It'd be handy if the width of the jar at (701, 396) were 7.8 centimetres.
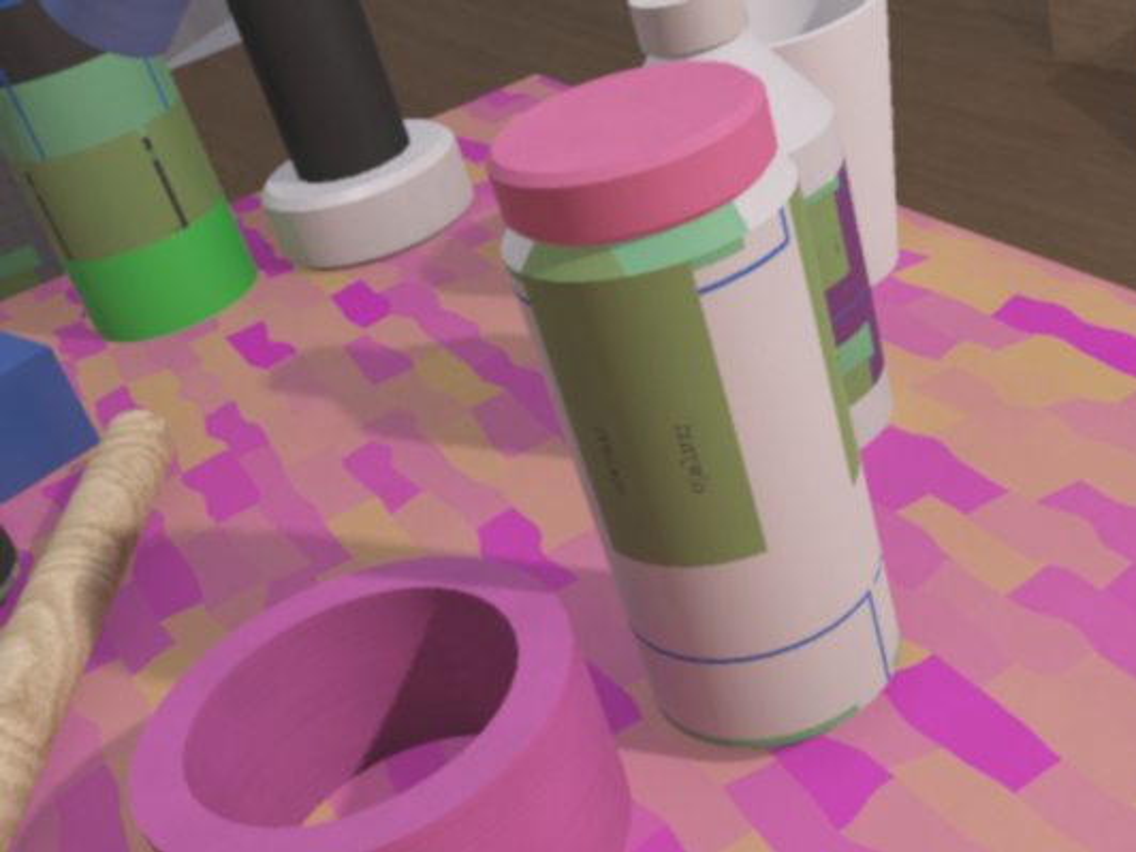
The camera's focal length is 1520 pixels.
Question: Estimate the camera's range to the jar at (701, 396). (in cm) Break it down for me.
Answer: Actual size ≈ 5.9 cm
Edge pixels: (570, 453), (837, 364)
Size in the image = sqrt((837 - 570)^2 + (453 - 364)^2) = 281 px
Depth = focal length * actual size / size in the image = 1520 * 5.9 / 281 = 31.9 cm
